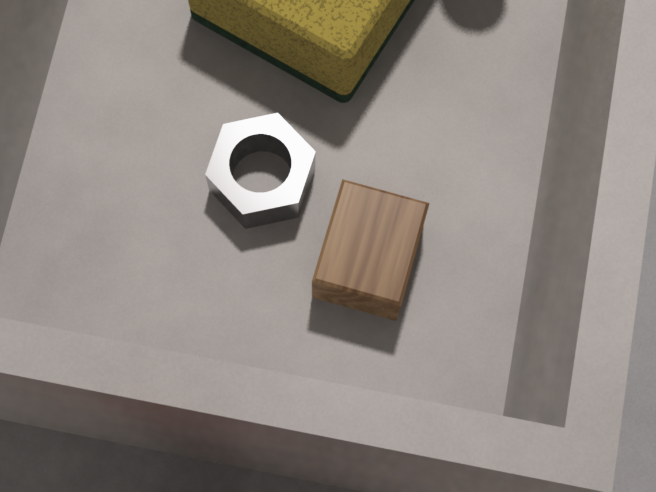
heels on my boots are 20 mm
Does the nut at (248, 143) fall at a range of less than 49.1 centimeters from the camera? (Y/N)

Y

